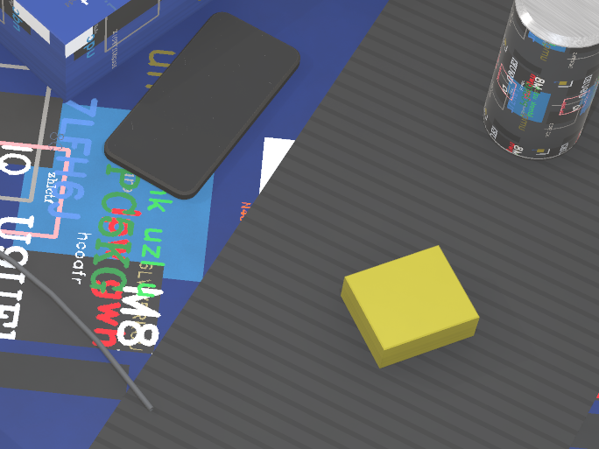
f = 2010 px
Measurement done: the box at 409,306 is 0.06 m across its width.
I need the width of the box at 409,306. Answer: 0.06 m
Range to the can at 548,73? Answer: 1.06 m.
